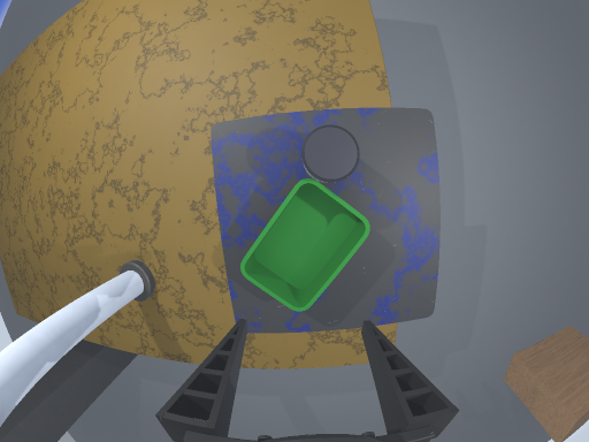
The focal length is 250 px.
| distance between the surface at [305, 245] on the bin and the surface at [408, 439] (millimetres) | 371 |
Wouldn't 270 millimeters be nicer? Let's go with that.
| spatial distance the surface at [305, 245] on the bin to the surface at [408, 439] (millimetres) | 371 |
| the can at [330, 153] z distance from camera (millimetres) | 304 |
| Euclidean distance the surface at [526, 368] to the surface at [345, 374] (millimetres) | 1432 |
